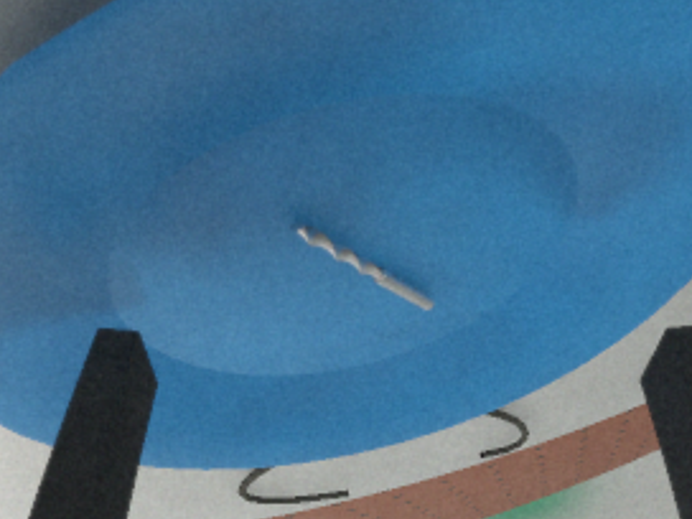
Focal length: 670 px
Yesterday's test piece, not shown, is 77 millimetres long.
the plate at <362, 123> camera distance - 111 millimetres
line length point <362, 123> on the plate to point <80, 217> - 51 millimetres
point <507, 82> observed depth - 107 millimetres
